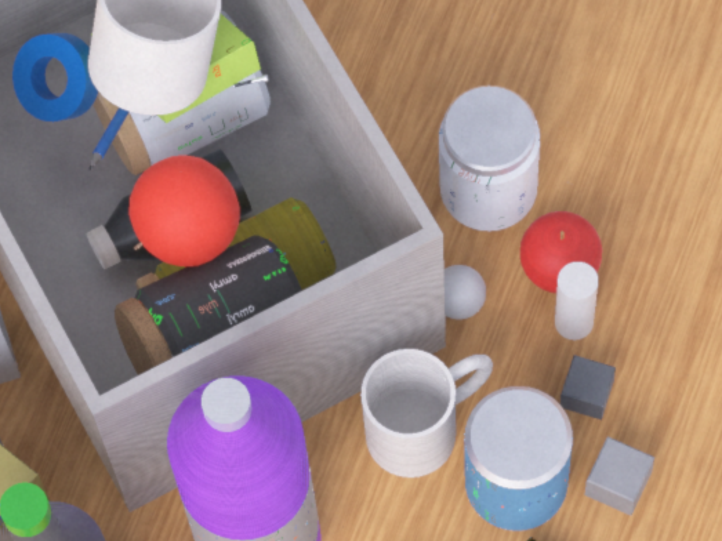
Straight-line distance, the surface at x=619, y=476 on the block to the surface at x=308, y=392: 23 centimetres.
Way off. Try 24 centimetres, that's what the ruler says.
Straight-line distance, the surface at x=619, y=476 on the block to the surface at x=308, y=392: 24 centimetres.
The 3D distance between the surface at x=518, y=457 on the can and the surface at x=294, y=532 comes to 17 centimetres.
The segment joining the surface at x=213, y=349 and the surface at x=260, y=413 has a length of 10 centimetres.
